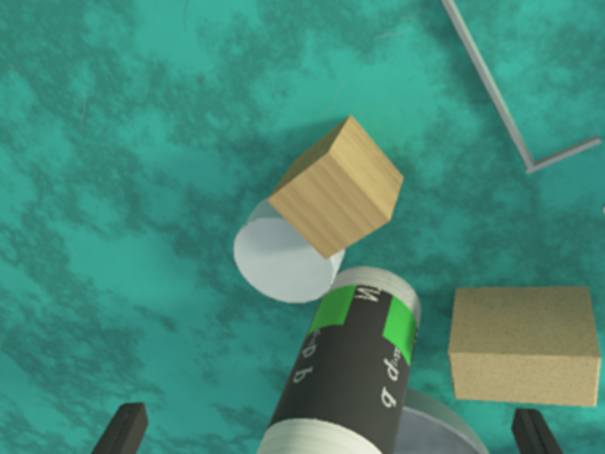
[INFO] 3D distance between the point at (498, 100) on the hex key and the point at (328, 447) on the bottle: 15 centimeters
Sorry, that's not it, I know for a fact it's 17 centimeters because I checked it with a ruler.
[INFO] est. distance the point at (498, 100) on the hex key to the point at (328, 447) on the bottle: 17 centimeters
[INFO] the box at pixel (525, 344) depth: 25 centimeters
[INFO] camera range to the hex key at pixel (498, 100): 23 centimeters
